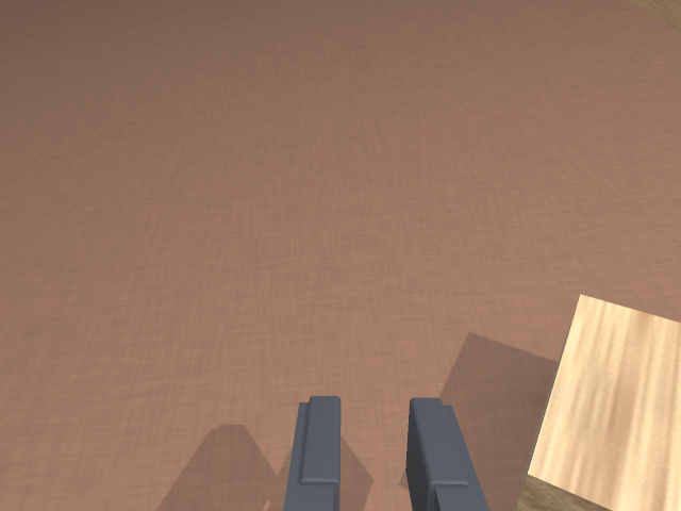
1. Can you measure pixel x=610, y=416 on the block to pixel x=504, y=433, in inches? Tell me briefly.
Somewhere around 2.1in.
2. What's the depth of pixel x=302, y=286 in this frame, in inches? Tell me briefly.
It's 9.8in away.
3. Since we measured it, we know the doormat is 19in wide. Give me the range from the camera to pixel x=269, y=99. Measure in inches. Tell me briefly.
15.9in.
